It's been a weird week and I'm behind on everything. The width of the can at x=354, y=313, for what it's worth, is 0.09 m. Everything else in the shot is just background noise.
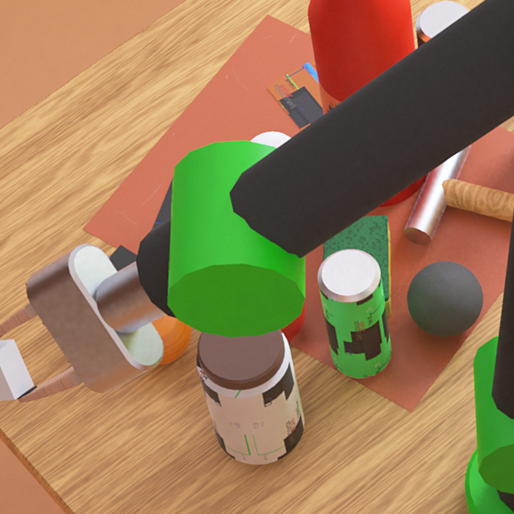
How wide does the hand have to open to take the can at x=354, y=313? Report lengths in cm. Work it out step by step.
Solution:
Real span = 9.0 cm, as given
So the width is 9.0 cm.
